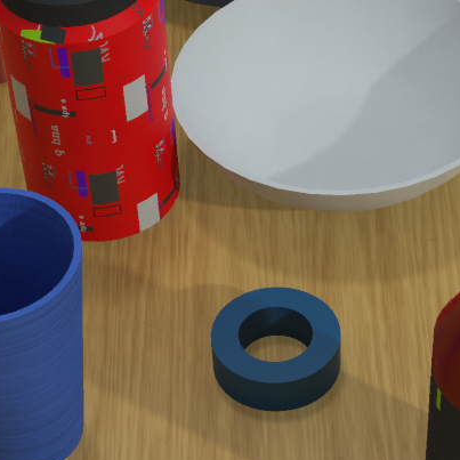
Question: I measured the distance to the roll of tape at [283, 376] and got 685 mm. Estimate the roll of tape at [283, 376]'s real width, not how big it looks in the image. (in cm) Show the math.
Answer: Distance ≈ 68.5 cm (as stated)
Opposite edges: (211, 349), (340, 349)
Apparent size = 340 - 211 = 129 px
Focal length ≈ 1710 px
Actual size = distance * apparent size / focal length = 68.5 * 129 / 1710 = 5.2 cm
